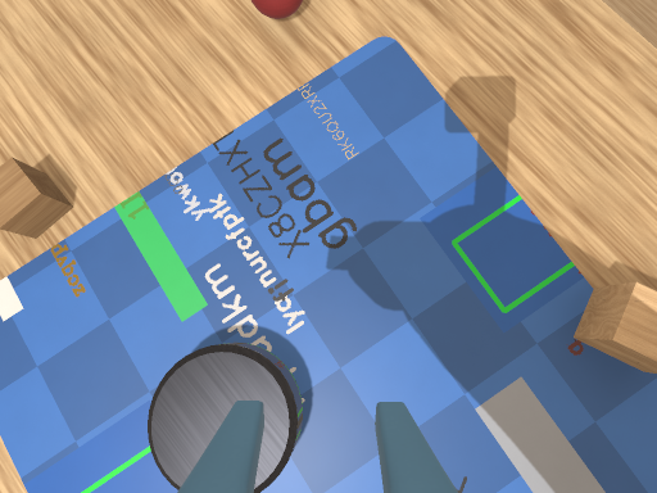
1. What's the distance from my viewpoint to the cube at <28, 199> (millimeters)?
278 mm.
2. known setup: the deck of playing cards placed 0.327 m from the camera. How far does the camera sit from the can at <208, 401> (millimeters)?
248 mm.
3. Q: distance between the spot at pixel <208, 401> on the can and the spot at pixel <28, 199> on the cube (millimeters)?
169 mm.
